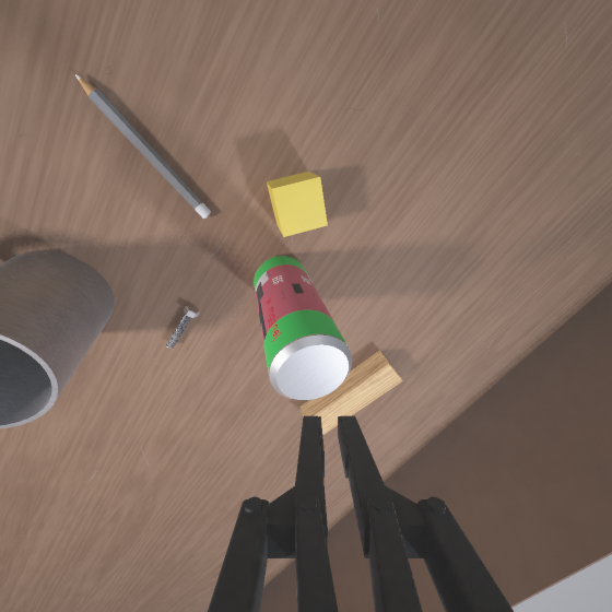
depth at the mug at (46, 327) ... 17.1 cm.
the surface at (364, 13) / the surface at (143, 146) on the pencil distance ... 17.8 cm.
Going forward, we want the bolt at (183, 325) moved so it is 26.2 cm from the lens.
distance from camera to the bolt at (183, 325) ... 27.1 cm.
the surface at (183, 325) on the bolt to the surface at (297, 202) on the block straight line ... 16 cm.
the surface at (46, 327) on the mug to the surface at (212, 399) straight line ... 20.5 cm.
